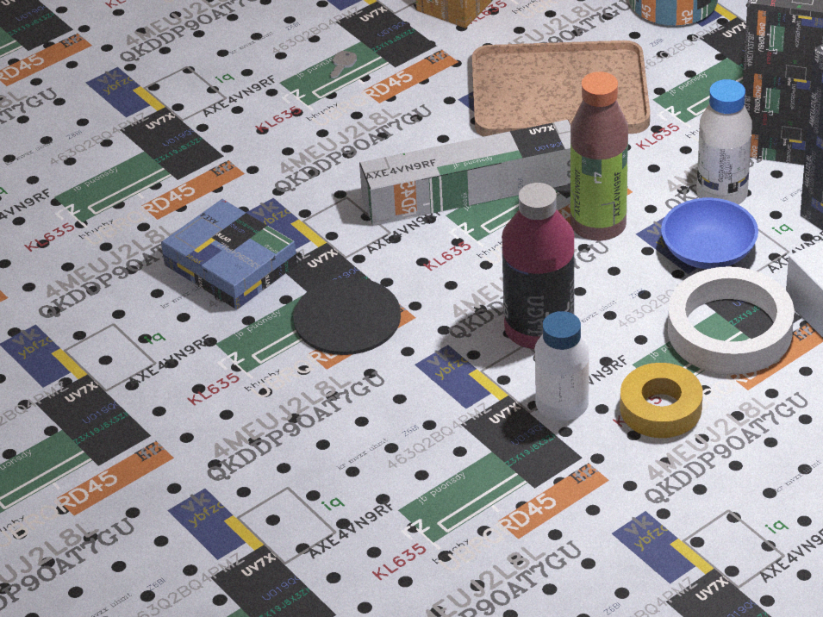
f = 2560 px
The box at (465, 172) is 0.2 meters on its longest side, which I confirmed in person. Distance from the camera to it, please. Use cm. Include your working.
Physical size = 20.0 cm, as given
Opposite edges: (362, 194), (570, 152)
Apparent size = sqrt((570 - 362)^2 + (194 - 152)^2) = 212 px
Depth = focal length * physical size / apparent size = 2560 * 20.0 / 212 = 241.5 cm
